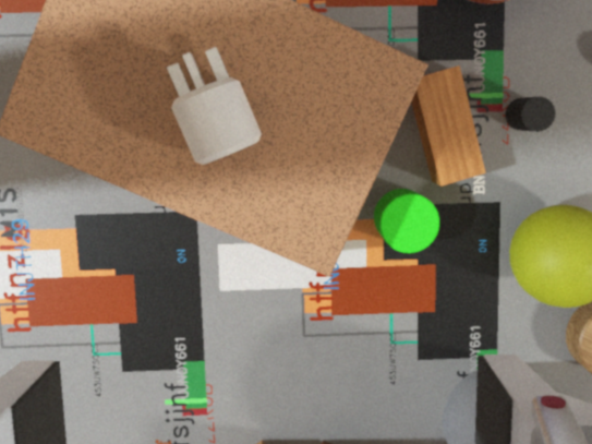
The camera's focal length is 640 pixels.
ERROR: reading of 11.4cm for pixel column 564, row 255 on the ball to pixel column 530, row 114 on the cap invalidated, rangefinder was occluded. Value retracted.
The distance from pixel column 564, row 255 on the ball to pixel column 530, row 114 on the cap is 9.1cm.
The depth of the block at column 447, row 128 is 40.3cm.
